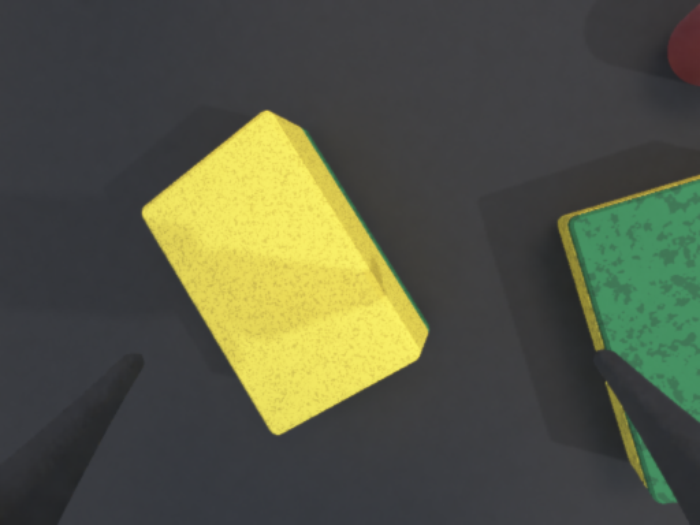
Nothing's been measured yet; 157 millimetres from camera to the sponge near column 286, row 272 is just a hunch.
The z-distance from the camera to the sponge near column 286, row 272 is 164 millimetres.
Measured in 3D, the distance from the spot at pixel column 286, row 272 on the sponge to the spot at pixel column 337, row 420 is 81 millimetres.
